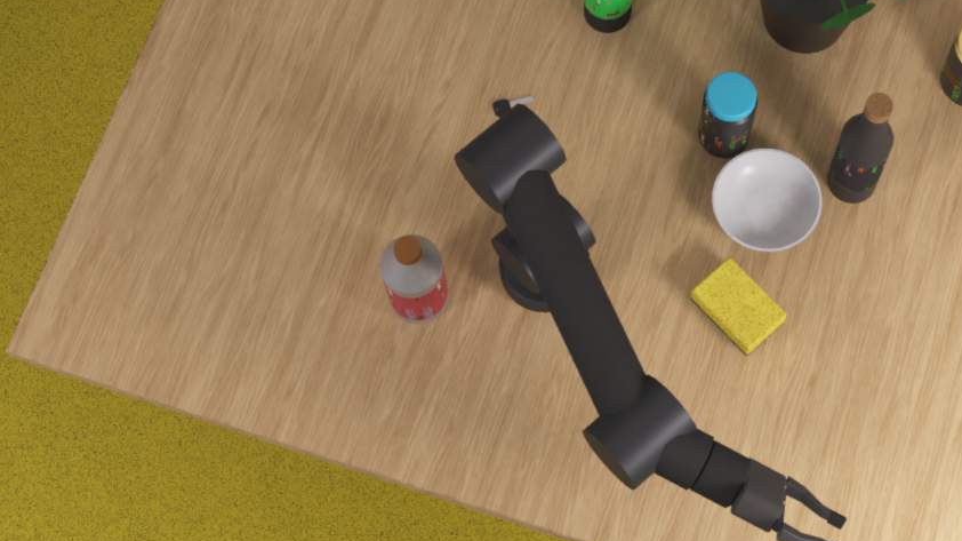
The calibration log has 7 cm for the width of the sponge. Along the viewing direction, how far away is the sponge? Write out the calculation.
Real size ≈ 7.0 cm (given)
Edges: (717, 327), (757, 286)
Apparent size = sqrt((757 - 717)^2 + (327 - 286)^2) = 57 px
Focal length ≈ 1920 px
Distance = focal length * real size / apparent size = 1920 * 7.0 / 57 = 235.8 cm
